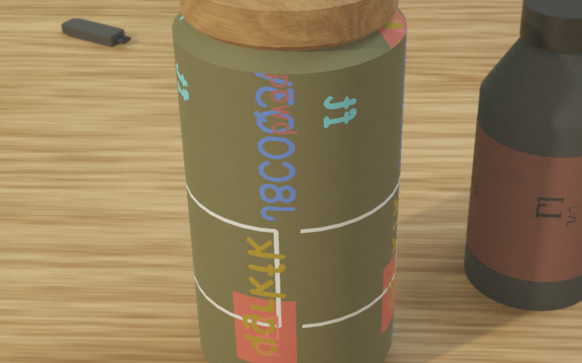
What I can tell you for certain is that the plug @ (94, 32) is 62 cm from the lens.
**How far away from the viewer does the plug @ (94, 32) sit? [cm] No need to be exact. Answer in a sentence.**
Seen from the camera, the plug @ (94, 32) lies at a depth of 62 cm.

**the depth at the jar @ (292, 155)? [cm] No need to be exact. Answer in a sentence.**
The camera is separated from the jar @ (292, 155) by 30 cm.

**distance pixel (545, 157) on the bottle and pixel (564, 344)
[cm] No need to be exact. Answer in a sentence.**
The straight-line distance between pixel (545, 157) on the bottle and pixel (564, 344) is 8 cm.

